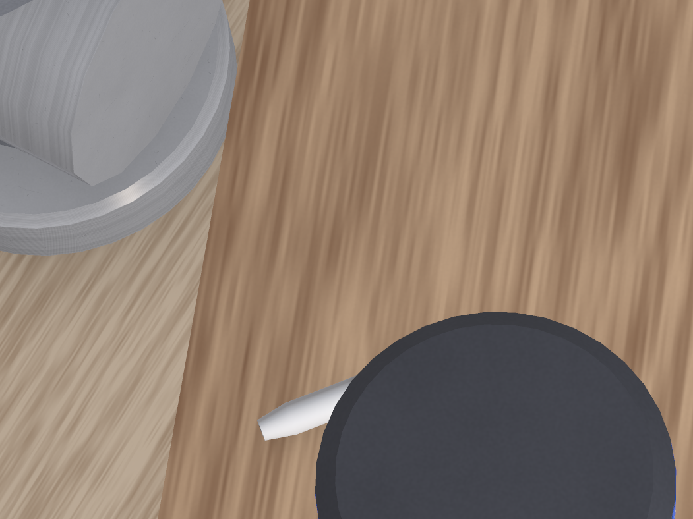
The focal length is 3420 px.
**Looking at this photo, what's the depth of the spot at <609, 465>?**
I'd estimate 0.62 metres.

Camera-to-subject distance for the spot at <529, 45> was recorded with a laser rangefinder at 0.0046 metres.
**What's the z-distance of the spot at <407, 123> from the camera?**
Roughly 0.783 metres from the viewpoint.

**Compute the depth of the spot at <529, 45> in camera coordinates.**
That 0.0046 metres doesn't fit this picture. I'd estimate 0.788 metres.

